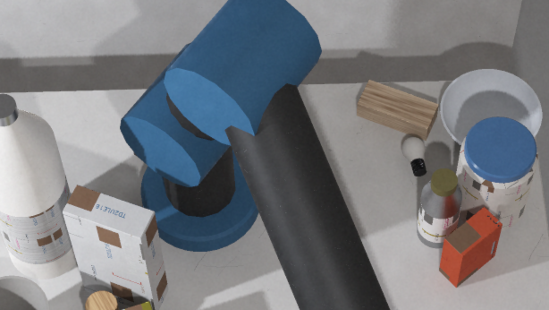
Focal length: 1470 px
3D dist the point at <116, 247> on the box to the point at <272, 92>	0.29 metres
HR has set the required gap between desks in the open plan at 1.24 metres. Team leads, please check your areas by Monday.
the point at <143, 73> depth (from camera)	2.1 metres
